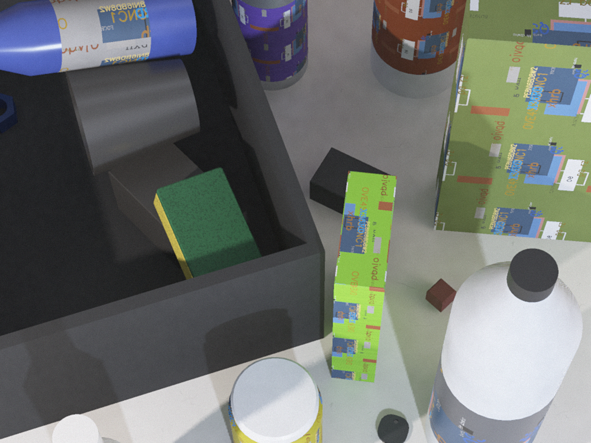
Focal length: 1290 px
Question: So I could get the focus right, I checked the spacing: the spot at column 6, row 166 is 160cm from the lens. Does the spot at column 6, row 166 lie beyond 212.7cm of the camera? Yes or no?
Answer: no

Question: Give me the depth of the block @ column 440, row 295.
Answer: 148.9cm

